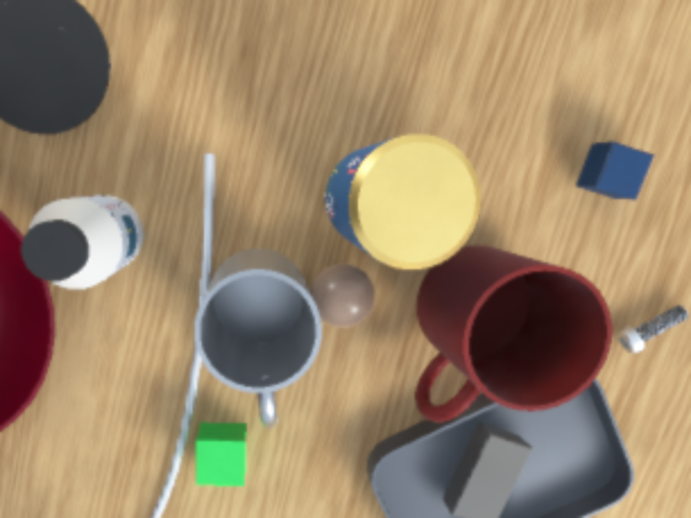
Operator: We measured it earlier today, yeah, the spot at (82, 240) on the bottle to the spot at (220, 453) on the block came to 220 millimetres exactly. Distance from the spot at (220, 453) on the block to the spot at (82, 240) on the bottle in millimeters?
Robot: 220 millimetres
